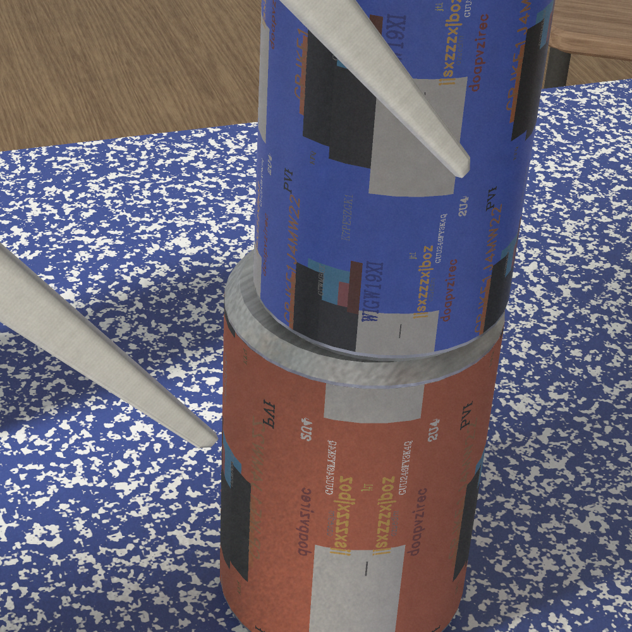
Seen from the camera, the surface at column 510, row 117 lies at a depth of 322 mm.
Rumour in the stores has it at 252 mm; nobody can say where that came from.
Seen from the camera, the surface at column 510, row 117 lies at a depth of 322 mm.
